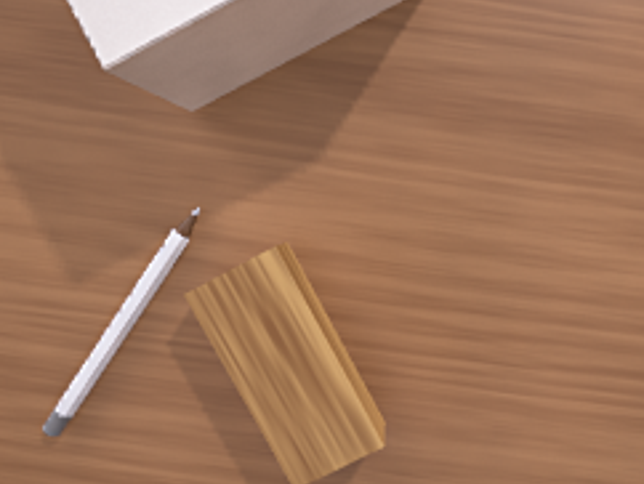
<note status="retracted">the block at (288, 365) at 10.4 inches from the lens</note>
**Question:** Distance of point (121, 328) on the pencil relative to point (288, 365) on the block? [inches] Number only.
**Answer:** 2.9

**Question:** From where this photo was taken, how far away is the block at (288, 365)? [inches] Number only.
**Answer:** 8.3

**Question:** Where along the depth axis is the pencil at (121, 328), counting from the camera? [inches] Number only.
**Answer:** 9.3

